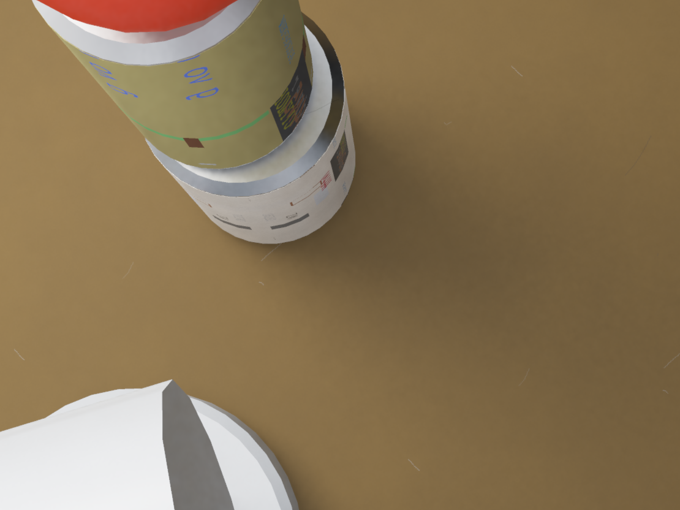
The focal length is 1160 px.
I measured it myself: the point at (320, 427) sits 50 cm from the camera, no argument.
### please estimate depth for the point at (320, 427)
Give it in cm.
50 cm

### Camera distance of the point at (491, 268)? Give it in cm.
50.7 cm

